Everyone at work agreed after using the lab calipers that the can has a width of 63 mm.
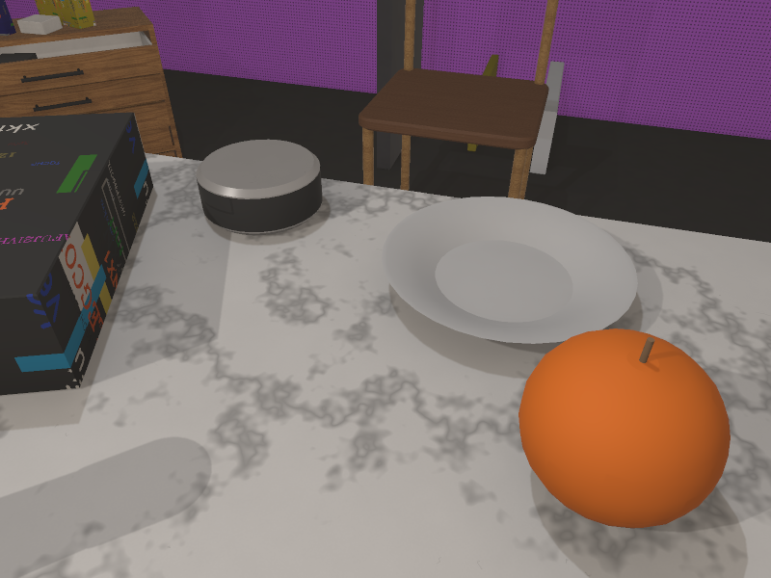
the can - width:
63 mm.
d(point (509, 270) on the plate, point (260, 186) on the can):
131 mm.
